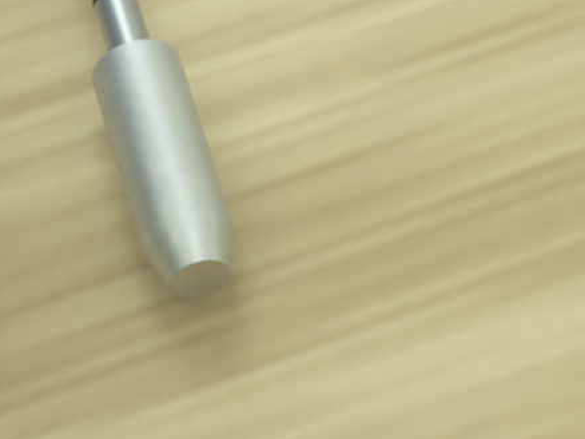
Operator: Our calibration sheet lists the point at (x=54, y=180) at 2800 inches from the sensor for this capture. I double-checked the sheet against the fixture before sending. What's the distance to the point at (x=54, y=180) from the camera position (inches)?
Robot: Roughly 25 inches. The 2800 inches figure must have the wrong number or unit.
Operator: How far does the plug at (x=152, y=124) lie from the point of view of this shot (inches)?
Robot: I'd estimate 24.6 inches.
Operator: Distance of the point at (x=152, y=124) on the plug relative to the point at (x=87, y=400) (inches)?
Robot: Roughly 1.6 inches.
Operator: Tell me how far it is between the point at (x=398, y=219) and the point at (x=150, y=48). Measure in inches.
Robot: 1.7 inches or so.
